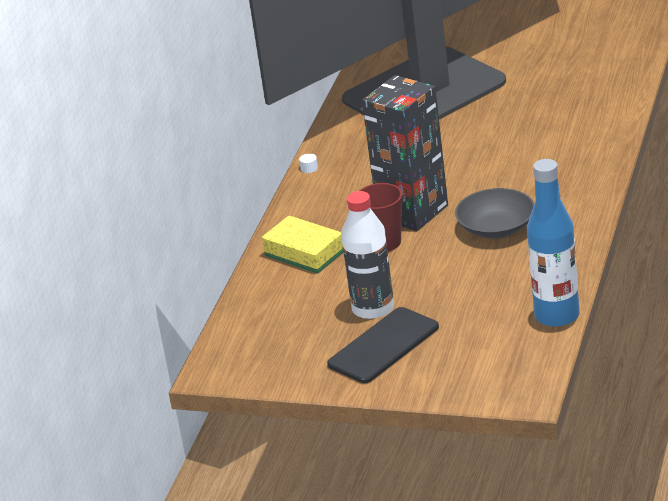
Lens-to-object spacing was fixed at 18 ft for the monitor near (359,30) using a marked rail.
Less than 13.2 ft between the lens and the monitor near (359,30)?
No.
